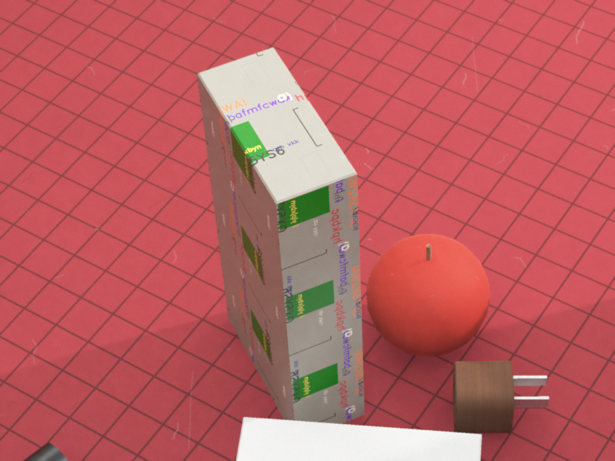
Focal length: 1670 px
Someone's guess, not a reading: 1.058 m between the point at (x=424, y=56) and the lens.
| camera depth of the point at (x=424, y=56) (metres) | 1.025 |
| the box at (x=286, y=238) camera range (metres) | 0.725 |
